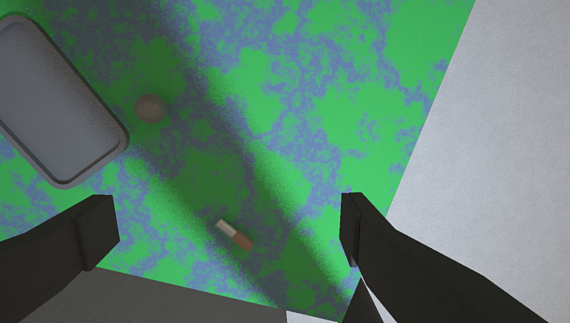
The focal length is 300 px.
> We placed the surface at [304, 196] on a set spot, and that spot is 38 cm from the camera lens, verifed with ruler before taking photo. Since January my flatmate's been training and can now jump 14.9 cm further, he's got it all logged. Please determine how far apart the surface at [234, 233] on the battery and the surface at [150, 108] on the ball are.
approximately 17.5 cm
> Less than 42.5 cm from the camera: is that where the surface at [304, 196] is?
yes
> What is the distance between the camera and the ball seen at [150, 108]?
approximately 31.3 cm
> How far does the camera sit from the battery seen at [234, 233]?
approximately 37.1 cm
